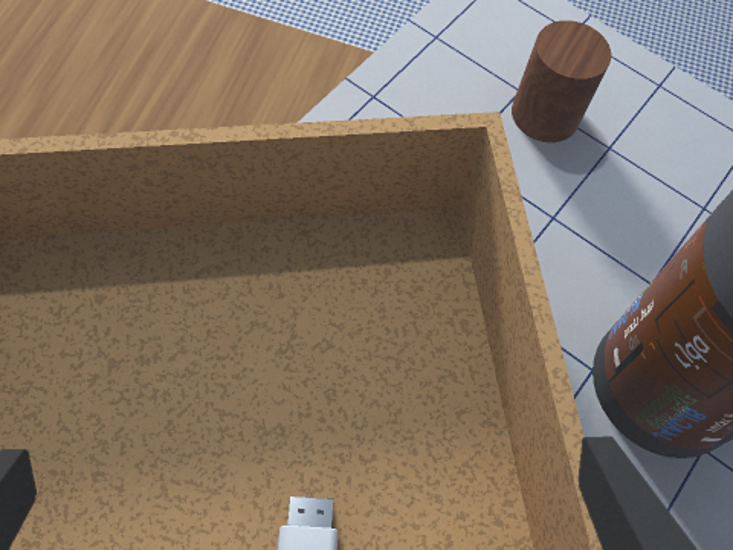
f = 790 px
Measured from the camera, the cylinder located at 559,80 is 35 cm away.
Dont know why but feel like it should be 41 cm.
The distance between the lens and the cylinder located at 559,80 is 35 cm.
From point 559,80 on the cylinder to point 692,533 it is 20 cm.
